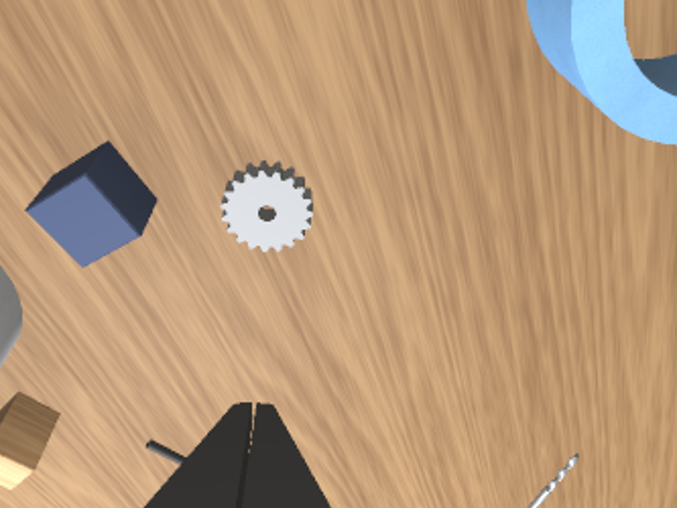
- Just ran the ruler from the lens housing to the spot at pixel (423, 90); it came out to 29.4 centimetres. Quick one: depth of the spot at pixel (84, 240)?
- 28.8 centimetres
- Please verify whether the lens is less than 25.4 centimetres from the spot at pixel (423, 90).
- nope
